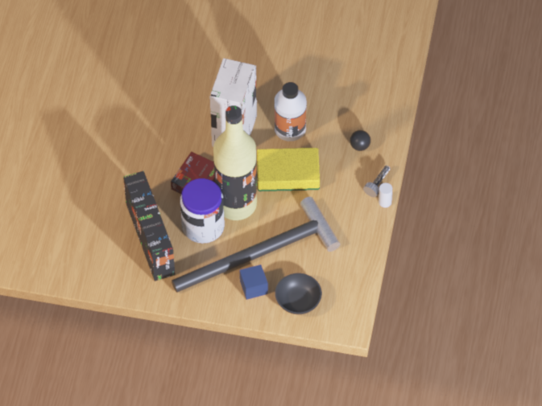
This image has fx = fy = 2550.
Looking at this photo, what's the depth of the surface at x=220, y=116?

468 cm

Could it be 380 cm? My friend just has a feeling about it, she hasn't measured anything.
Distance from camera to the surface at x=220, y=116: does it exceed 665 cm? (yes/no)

no

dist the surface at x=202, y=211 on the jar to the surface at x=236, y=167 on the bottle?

10 cm

